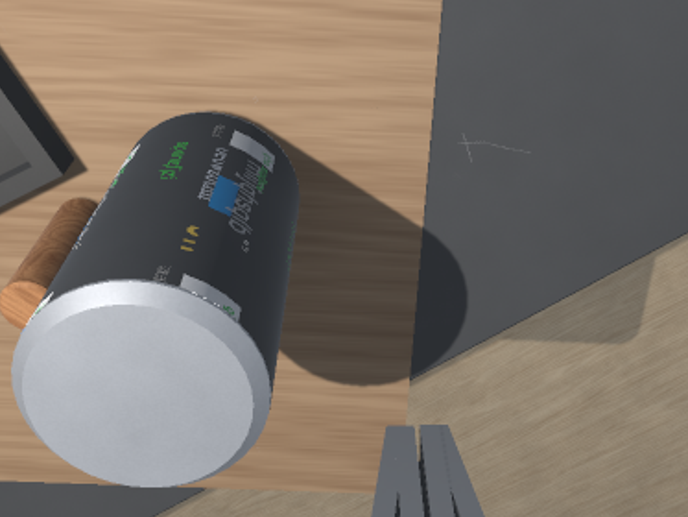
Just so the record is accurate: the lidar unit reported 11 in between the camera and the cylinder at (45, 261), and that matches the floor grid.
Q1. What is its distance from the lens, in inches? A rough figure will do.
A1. 11 in.

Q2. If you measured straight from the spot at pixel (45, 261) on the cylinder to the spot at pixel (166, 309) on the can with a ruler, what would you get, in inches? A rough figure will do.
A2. 4 in.

